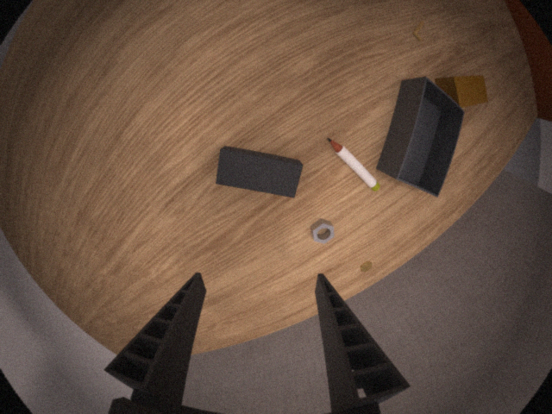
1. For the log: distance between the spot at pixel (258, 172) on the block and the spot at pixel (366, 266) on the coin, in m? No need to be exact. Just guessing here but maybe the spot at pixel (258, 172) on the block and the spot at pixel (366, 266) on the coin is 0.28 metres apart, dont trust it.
Straight line: 0.22 metres.
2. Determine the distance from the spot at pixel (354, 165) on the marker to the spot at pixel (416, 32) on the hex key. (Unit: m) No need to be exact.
It's about 0.21 metres.
